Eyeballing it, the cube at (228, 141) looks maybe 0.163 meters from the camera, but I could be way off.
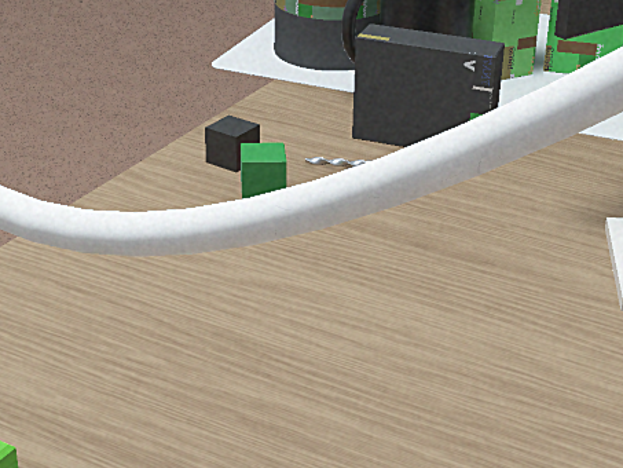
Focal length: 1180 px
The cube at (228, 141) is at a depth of 0.727 meters.
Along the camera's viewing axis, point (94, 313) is 0.593 meters out.
